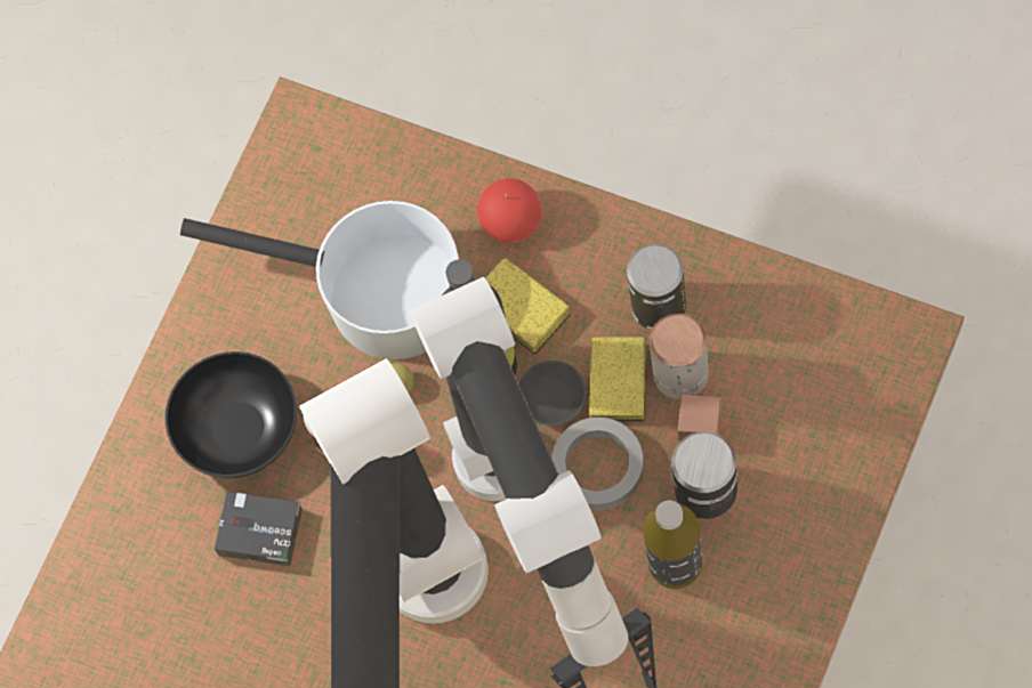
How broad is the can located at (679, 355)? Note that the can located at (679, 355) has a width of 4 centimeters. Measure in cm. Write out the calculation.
Actual size ≈ 4.0 cm, as given
No estimate is needed, so the answer is 4.0 cm.
